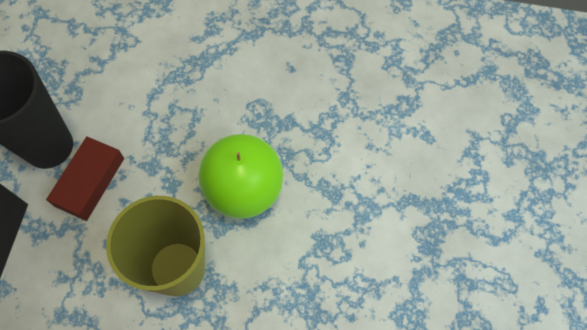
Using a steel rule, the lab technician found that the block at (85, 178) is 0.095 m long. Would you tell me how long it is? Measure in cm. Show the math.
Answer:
True span = 9.5 cm (from the question)
Answer: 9.5 cm
